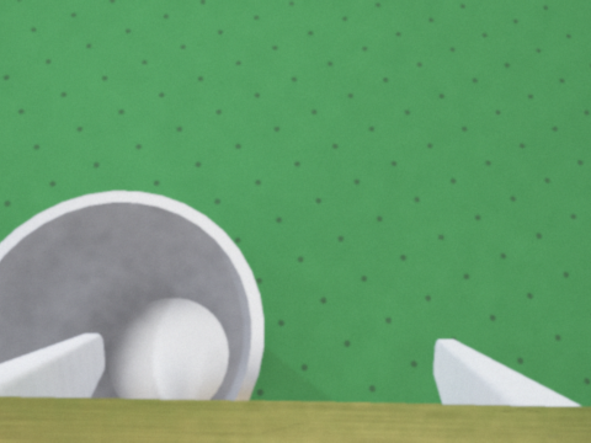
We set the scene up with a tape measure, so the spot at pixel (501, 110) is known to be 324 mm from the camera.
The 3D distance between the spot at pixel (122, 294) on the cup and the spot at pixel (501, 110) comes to 248 mm.
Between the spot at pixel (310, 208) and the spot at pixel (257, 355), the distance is 144 mm.
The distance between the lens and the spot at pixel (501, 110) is 324 mm.
